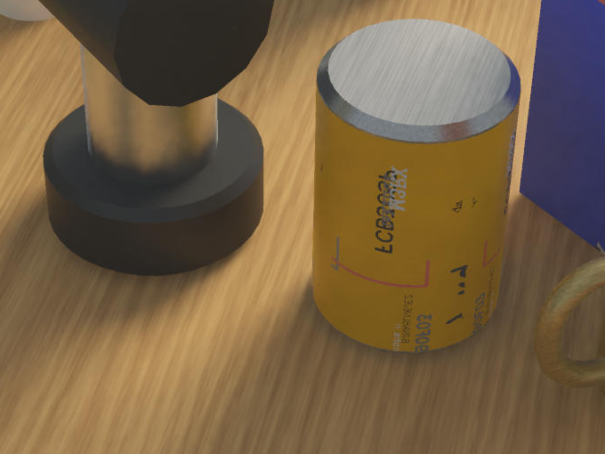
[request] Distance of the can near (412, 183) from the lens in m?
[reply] 0.652
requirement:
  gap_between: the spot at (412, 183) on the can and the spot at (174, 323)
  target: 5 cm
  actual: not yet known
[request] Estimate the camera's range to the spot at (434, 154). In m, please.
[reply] 0.643
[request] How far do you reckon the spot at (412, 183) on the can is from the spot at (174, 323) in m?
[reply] 0.125
